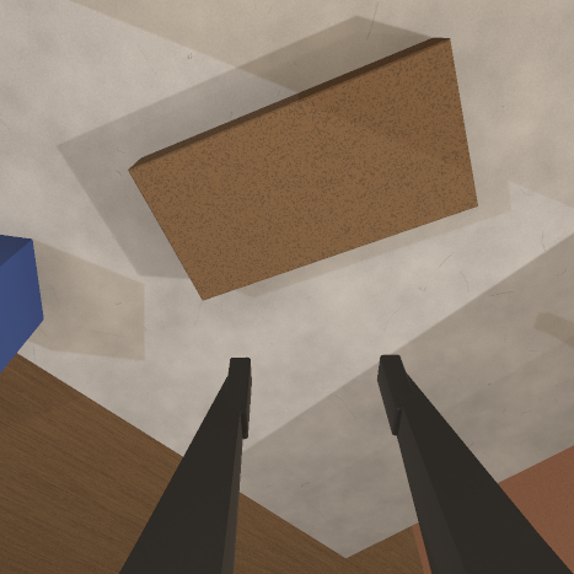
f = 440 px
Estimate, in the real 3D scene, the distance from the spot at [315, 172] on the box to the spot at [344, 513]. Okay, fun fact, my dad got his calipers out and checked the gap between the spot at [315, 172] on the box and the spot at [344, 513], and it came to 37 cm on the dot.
37 cm

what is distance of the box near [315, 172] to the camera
24.7 cm

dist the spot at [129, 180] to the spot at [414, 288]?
20.9 cm

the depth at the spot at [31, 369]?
153.5 cm

